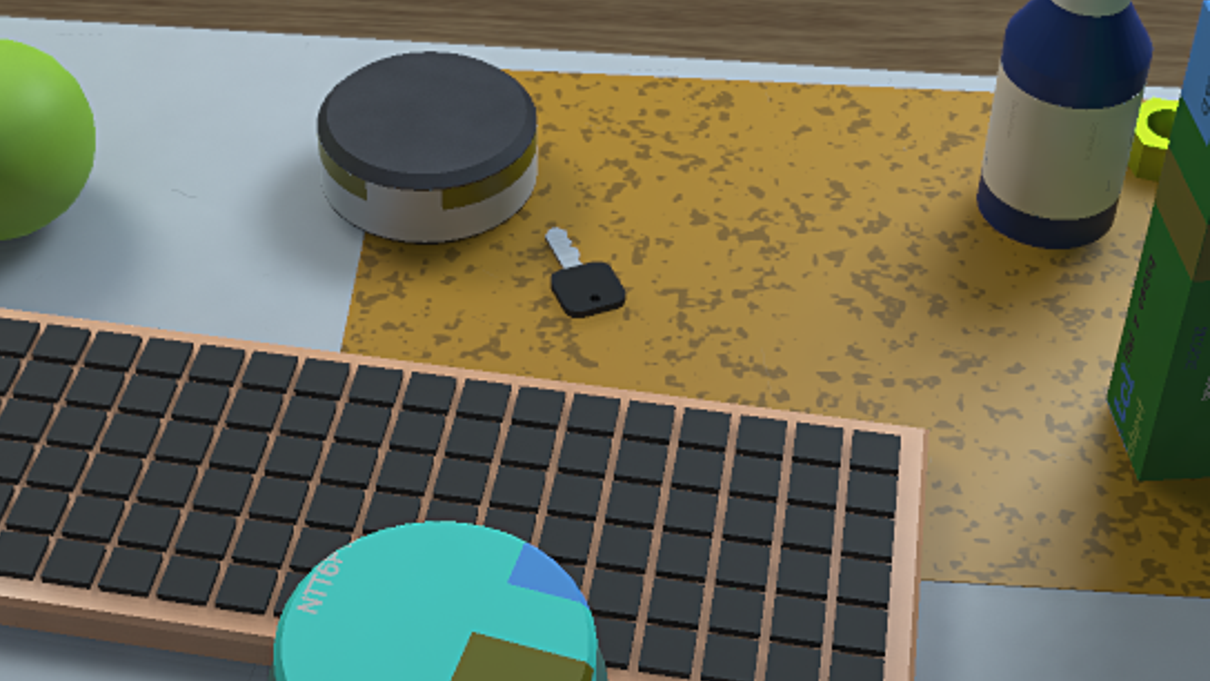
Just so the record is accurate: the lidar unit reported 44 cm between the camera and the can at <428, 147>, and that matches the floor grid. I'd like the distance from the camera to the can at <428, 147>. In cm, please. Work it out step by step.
Distance from the camera ≈ 44.0 cm (as stated)
So the depth is 44.0 cm.
